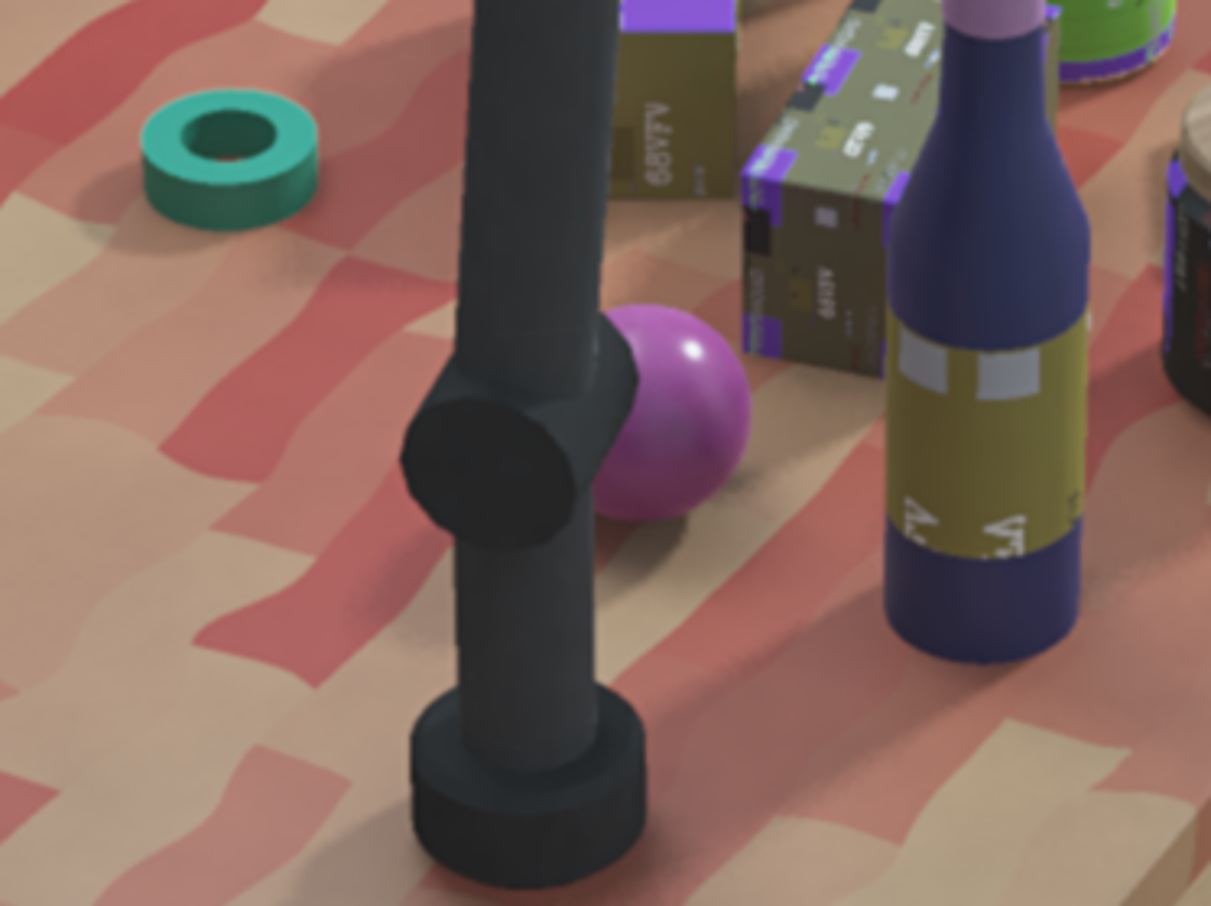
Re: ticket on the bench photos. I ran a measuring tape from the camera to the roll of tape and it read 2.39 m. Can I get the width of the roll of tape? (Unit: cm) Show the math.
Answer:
Depth ≈ 239.0 cm, as given
Edge pixels: (144, 160), (316, 160)
Span in the image = 316 − 144 = 172 px
Focal length ≈ 7350 px
True span = depth × span in the image ÷ focal length = 239.0 × 172 ÷ 7350 = 5.6 cm
